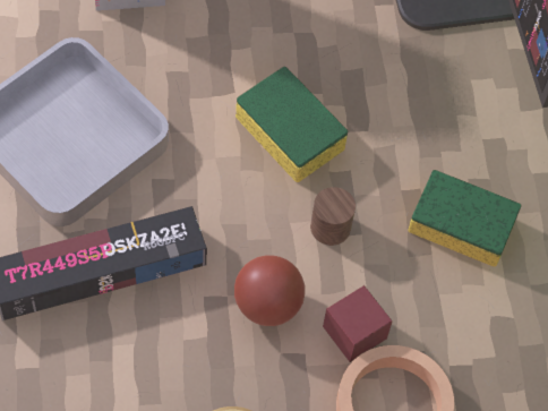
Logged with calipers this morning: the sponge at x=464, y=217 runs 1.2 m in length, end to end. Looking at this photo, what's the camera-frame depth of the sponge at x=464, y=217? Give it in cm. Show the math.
1.2 m can't be right, so I'll go by the picture.
Physical size ≈ 8.5 cm
Edges: (420, 199), (509, 236)
Size in pixels = √((509 - 420)² + (236 - 199)²) = 96 px
Focal length ≈ 1460 px
Distance from the camera = focal length × physical size / size in pixels = 1460 × 8.5 / 96 = 129.3 cm
